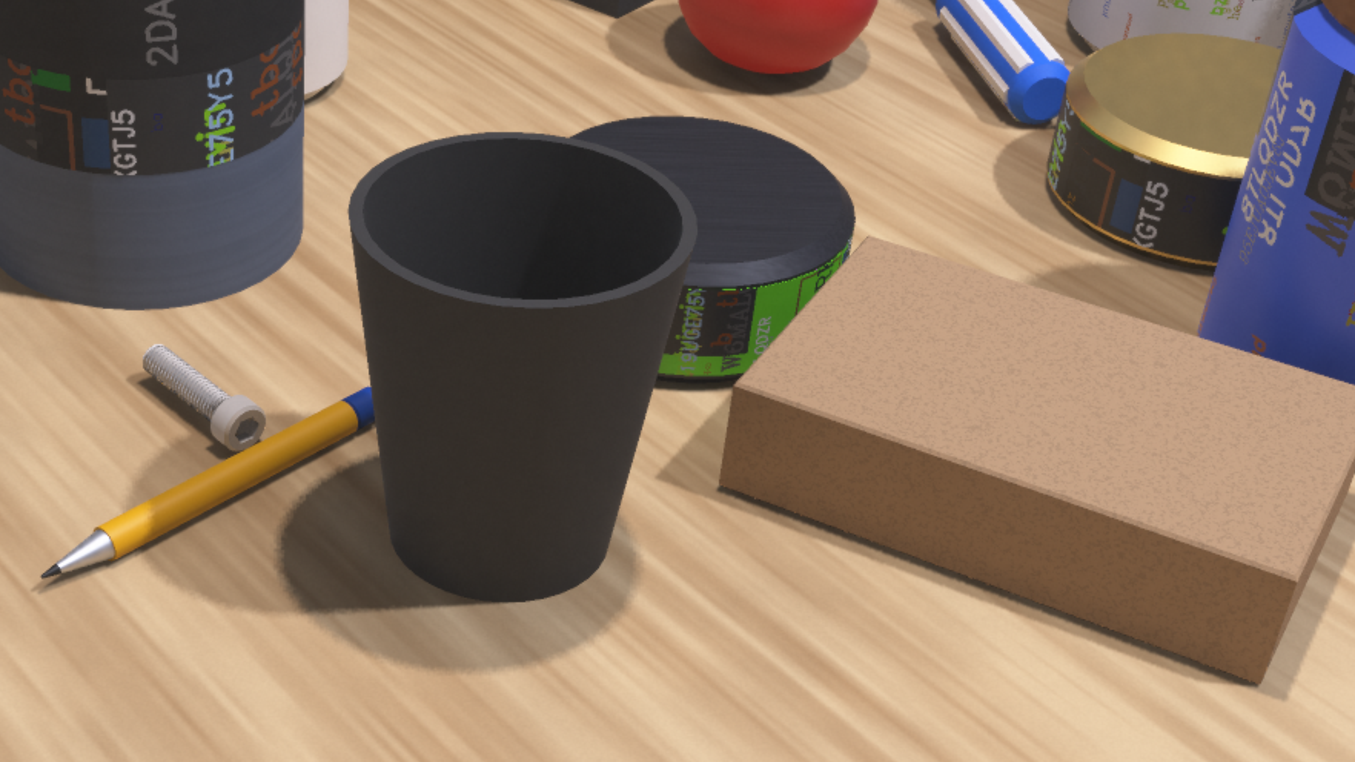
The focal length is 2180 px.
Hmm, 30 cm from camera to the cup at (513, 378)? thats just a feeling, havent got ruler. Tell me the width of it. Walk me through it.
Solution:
Depth ≈ 45.0 cm
Edges: (362, 323), (648, 404)
Span in the image = sqrt((648 - 362)^2 + (404 - 323)^2) = 297 px
Physical span = depth * span in the image / focal length = 45.0 * 297 / 2180 = 6.1 cm
